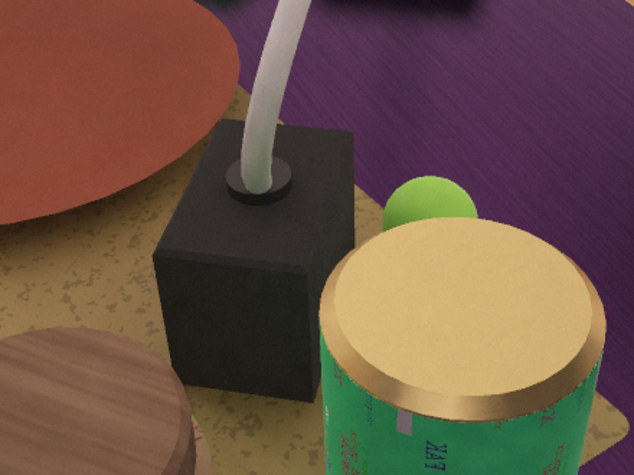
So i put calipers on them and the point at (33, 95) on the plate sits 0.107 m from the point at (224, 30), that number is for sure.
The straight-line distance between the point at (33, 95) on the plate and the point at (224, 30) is 0.107 m.
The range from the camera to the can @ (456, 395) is 0.245 m.
